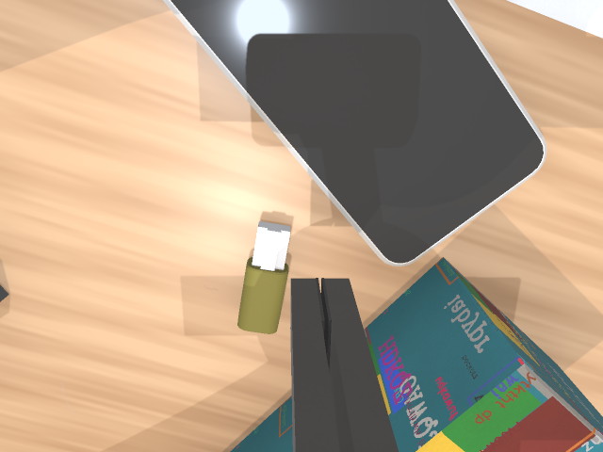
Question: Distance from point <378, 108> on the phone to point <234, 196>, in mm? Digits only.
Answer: 60

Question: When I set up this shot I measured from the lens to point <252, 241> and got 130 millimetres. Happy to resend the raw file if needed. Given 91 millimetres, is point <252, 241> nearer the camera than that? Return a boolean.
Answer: false

